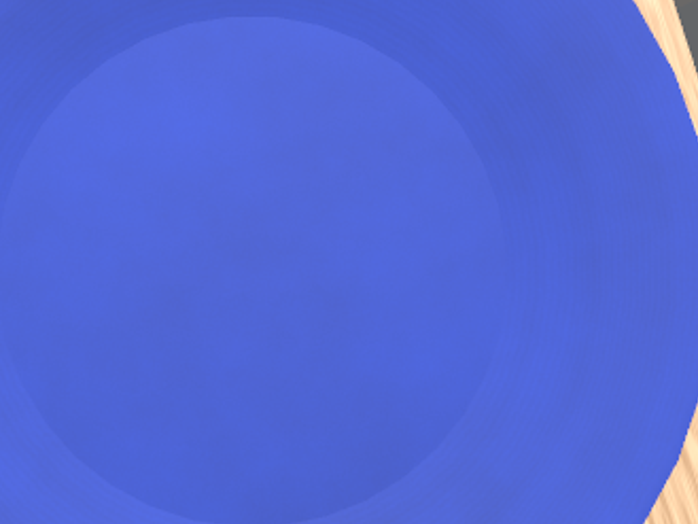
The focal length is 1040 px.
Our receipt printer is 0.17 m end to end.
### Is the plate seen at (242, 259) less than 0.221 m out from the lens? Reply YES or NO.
NO

